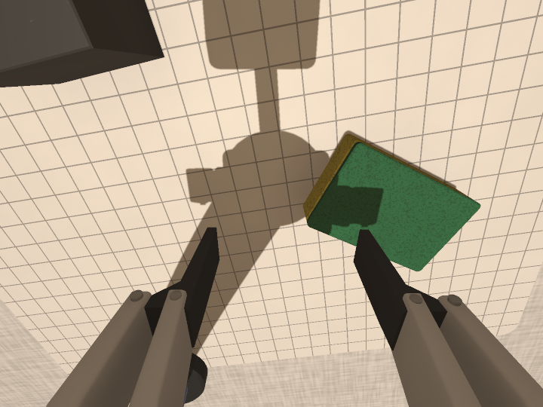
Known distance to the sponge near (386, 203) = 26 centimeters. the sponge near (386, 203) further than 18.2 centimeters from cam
Yes.

